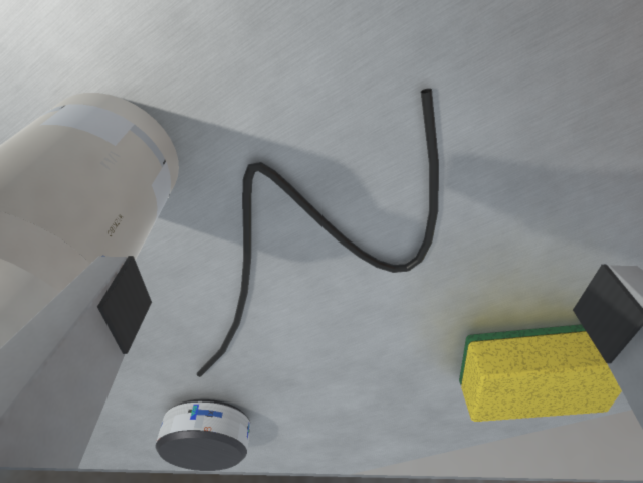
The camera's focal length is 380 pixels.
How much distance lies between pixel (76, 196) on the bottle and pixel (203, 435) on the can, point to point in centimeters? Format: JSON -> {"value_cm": 27.9}
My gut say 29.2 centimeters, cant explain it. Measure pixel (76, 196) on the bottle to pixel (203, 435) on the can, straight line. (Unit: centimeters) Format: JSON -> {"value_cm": 27.9}
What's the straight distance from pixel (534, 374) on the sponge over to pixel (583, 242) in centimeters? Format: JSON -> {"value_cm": 10}
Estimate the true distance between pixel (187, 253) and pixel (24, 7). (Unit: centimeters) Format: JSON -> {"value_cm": 14}
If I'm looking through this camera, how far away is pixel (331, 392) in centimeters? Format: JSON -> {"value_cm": 35.9}
